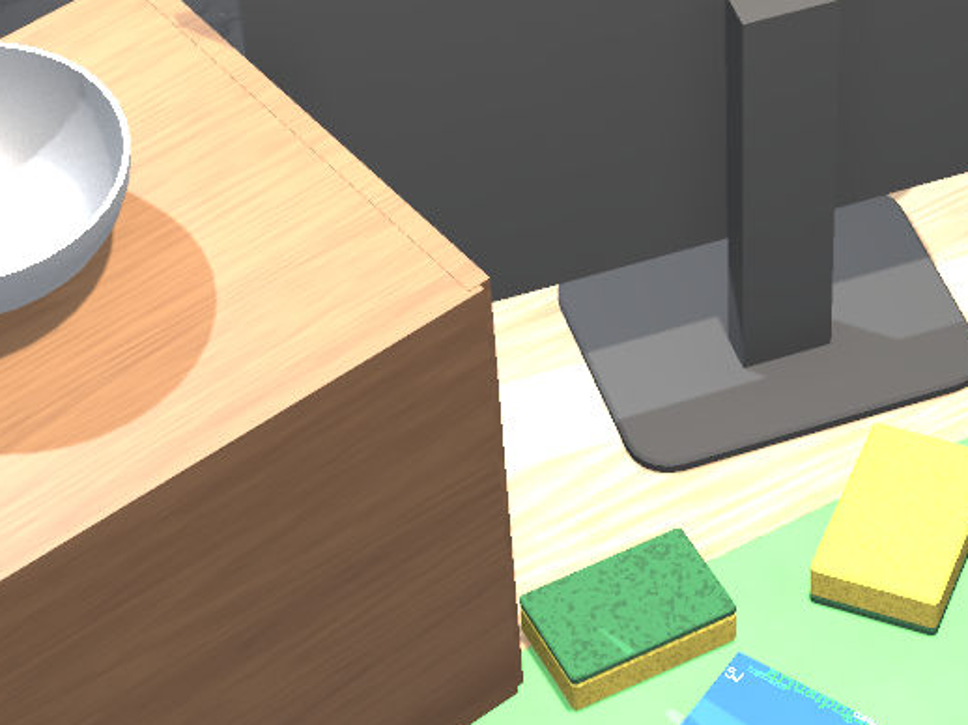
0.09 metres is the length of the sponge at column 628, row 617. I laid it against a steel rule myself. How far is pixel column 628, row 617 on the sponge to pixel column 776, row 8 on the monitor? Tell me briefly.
0.29 metres
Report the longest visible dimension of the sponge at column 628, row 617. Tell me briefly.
0.09 metres.
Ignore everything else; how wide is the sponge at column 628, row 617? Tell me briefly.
0.06 metres
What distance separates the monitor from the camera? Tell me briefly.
The depth is 1.51 metres.
